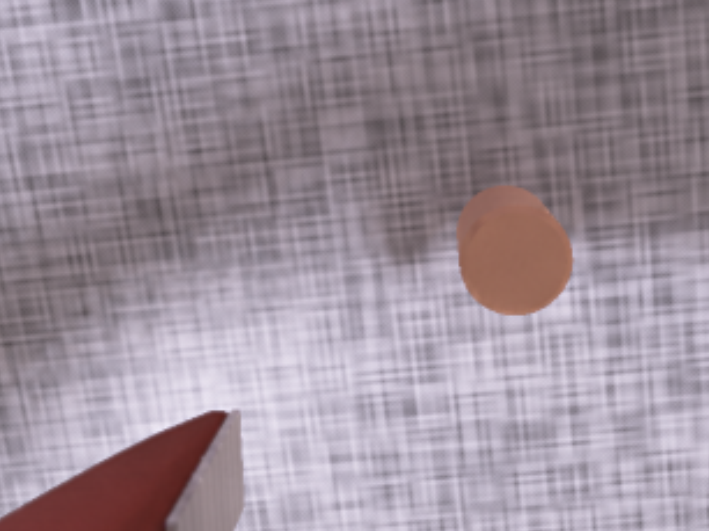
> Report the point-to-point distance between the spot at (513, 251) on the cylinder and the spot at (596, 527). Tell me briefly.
Roughly 9 cm.
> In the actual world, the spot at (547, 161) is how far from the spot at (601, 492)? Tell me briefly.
Around 8.7 cm.
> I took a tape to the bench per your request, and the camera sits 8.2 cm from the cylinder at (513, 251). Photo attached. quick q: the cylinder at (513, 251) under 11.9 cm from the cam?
yep
